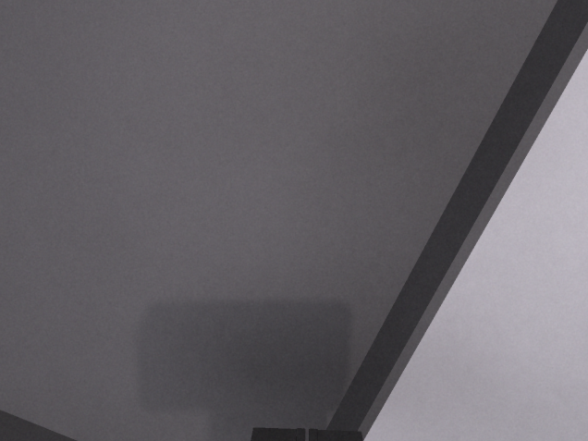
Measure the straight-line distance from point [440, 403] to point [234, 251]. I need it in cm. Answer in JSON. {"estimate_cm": 9.1}
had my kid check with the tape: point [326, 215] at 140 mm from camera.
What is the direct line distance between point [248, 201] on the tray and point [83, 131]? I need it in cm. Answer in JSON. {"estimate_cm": 5.8}
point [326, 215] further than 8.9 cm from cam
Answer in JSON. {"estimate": true}
